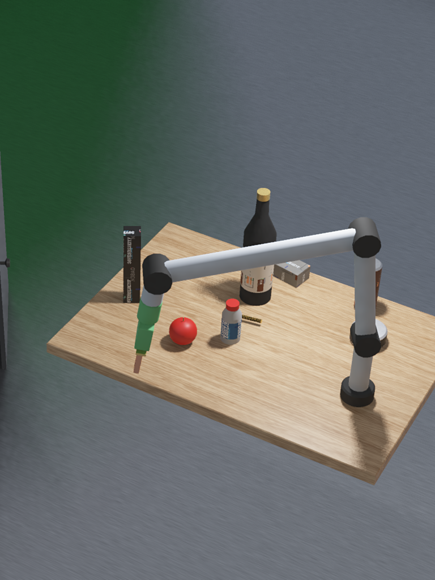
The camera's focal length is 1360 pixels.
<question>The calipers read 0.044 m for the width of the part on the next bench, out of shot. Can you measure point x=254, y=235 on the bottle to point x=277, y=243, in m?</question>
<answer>Approximately 0.41 m.</answer>
